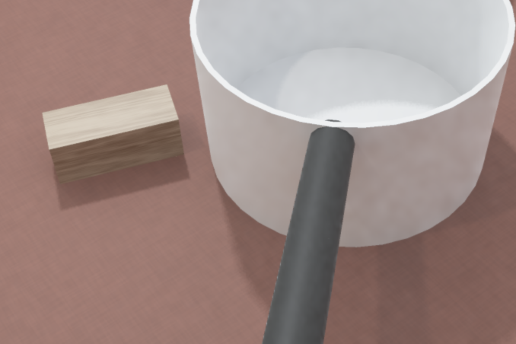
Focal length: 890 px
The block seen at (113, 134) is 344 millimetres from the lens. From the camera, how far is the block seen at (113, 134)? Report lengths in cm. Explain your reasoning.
Distance from the camera ≈ 34.4 cm, as given
Answer: 34.4 cm
